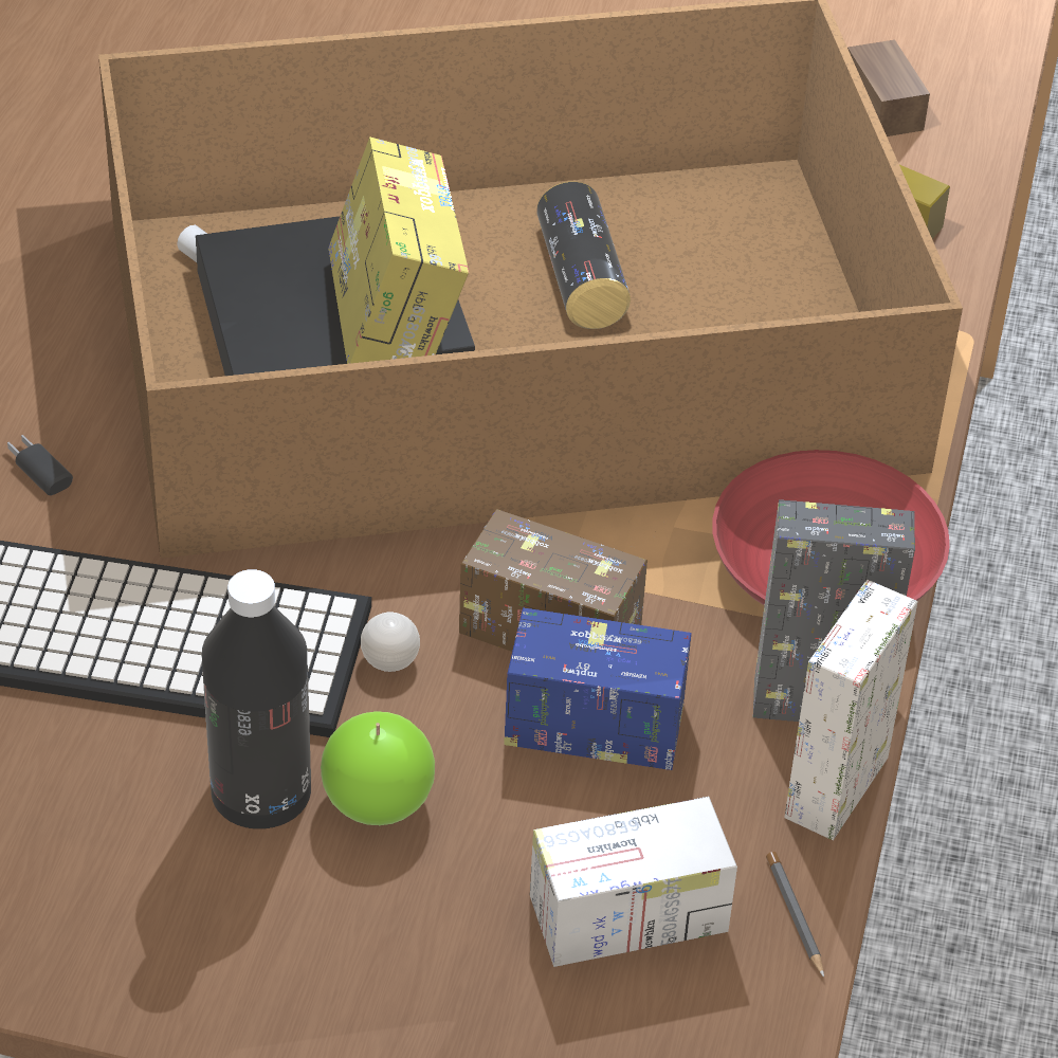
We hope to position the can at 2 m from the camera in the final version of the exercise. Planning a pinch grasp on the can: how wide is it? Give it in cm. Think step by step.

Distance from the camera ≈ 235.6 cm
Endpoints: (552, 265), (612, 245)
Size in pixels = √((612 − 552)² + (265 − 245)²) = 63 px
Focal length ≈ 2900 px
True size = distance from the camera × size in pixels ÷ focal length = 235.6 × 63 ÷ 2900 = 5.1 cm
